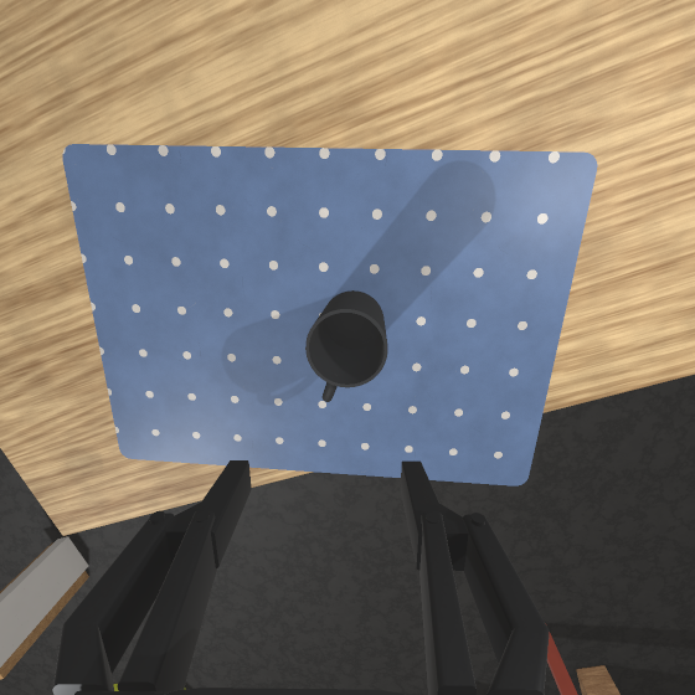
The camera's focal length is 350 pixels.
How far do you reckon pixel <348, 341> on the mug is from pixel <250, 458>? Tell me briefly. Just about 0.211 metres.
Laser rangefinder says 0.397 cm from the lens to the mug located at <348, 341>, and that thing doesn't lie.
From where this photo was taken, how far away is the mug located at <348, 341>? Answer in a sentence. That 0.397 cm doesn't fit this picture. I'd estimate 0.397 metres.
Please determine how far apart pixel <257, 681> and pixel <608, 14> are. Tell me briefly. approx 2.365 metres
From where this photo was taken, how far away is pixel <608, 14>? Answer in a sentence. The depth is 0.297 metres.
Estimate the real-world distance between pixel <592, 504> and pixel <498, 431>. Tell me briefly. About 1.123 metres, straight-line.
